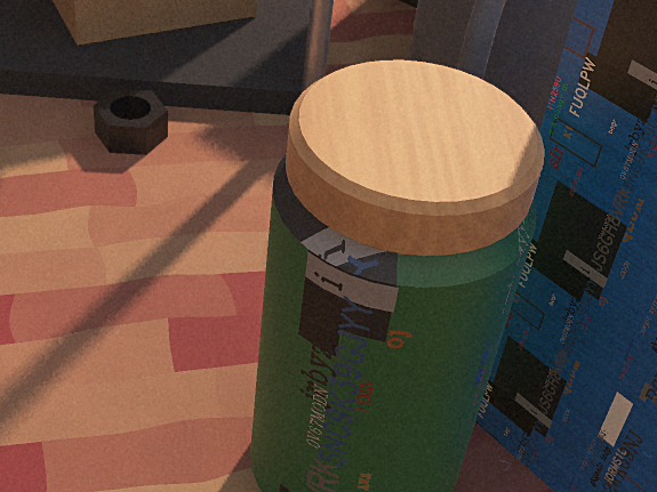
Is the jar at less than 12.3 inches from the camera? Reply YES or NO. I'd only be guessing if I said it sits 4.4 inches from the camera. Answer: YES
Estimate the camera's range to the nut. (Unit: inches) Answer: about 16.5 inches
